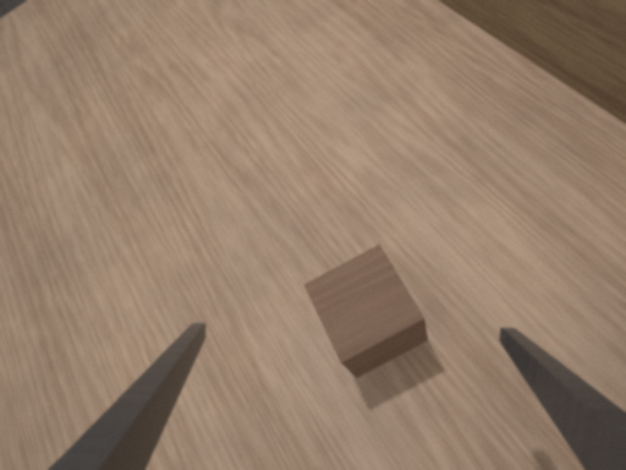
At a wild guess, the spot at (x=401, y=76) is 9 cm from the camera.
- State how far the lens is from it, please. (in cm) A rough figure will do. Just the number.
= 29
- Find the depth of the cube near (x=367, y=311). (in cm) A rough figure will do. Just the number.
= 19
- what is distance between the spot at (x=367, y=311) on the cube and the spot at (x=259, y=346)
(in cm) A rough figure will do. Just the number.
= 7
